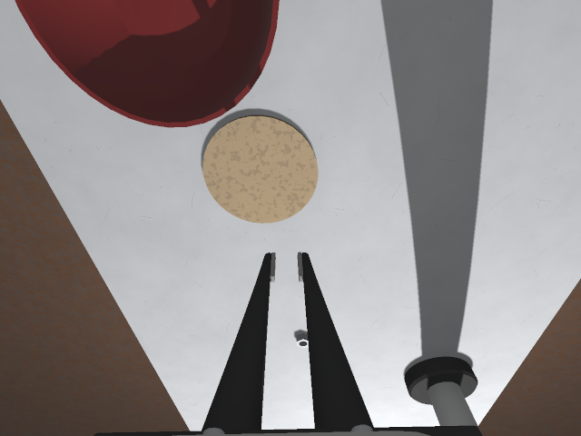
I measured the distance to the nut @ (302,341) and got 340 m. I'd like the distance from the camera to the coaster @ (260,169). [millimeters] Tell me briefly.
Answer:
The coaster @ (260,169) sits about 225 mm away.
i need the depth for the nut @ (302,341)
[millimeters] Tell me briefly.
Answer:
340 m can't be right. It looks like about 340 mm.
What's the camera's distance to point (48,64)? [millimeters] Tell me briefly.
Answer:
Depth: 190 mm.
